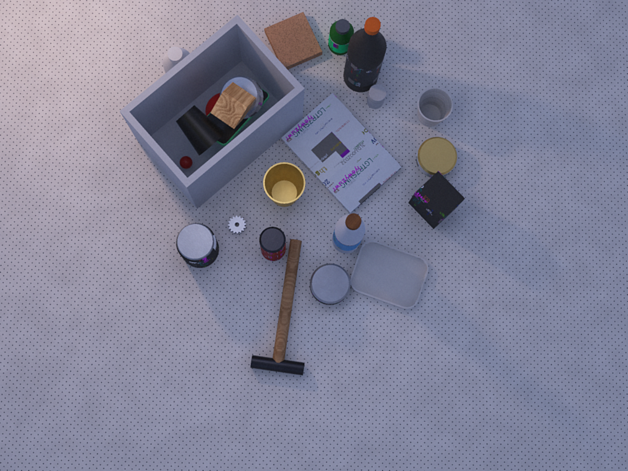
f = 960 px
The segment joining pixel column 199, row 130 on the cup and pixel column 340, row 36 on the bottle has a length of 0.4 meters.
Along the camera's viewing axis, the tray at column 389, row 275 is 2 meters out.
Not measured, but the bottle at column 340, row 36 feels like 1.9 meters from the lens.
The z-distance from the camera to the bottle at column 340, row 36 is 2 meters.
